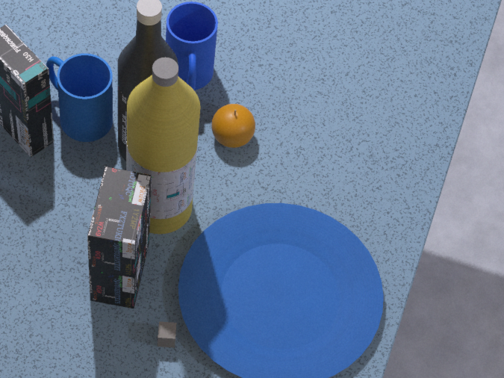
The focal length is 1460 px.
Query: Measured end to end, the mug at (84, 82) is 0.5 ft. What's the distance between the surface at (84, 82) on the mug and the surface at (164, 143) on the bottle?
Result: Around 1.2 ft
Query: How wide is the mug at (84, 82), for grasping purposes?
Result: Around 0.3 ft
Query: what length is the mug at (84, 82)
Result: 0.5 ft
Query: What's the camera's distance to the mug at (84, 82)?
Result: Around 8.4 ft
